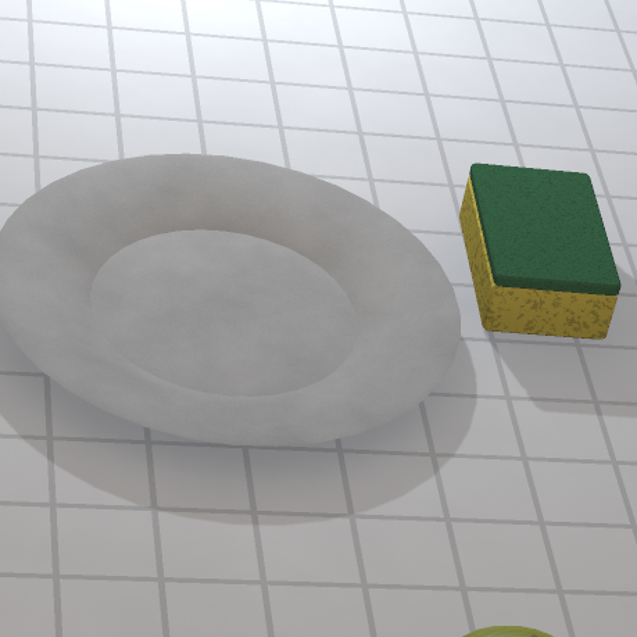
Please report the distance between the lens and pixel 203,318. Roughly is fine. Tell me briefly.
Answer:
Around 104 centimetres.
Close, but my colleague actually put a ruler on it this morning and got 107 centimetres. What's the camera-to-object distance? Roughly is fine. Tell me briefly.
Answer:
According to the information above, 107 centimetres.
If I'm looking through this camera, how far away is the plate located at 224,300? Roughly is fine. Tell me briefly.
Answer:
It's 108 centimetres away.
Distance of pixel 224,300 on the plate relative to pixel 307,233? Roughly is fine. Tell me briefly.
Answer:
I get 6 centimetres.
